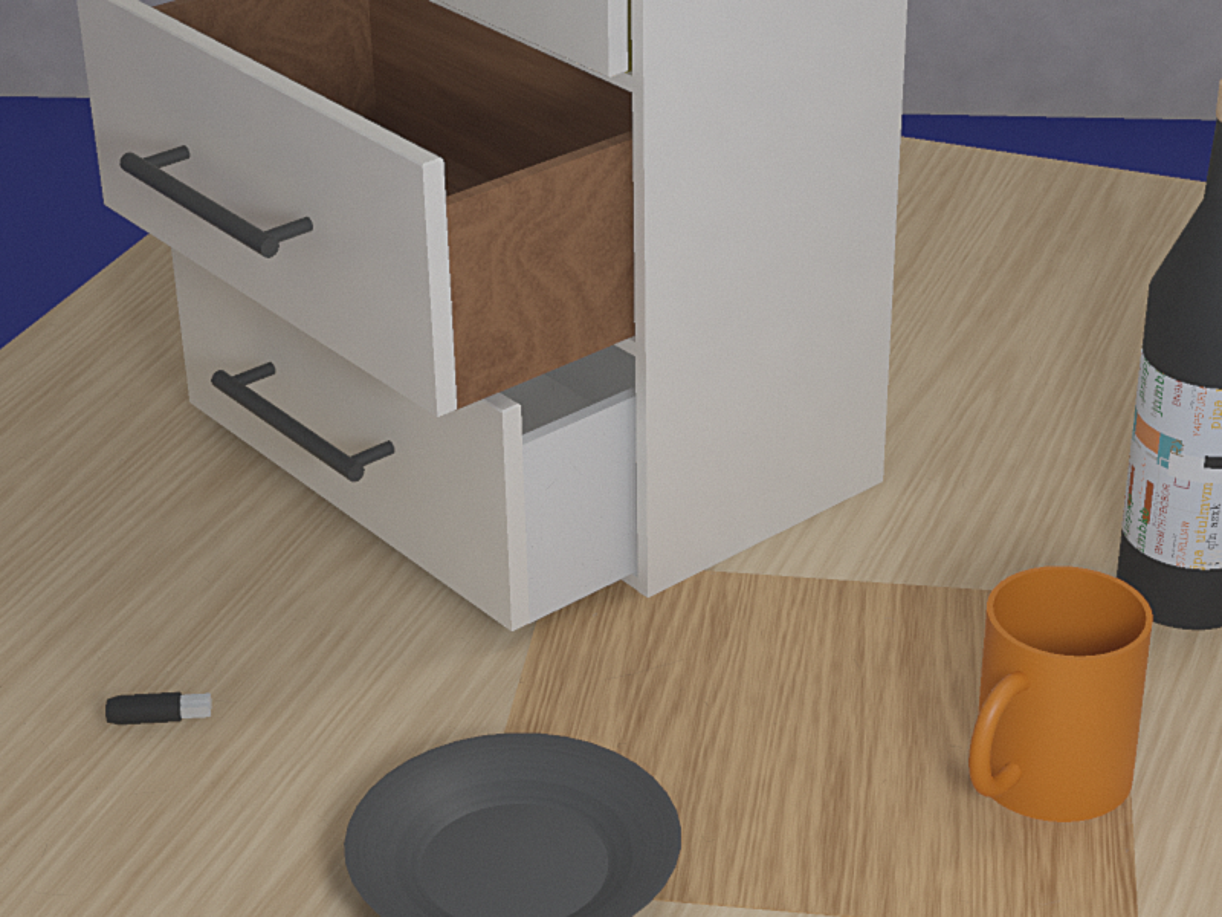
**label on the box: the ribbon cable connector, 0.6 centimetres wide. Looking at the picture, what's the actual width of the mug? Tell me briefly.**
Measured across, the mug comes to 7.6 centimetres.

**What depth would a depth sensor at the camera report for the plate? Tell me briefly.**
Along the camera's viewing axis, the plate is 118.4 centimetres out.

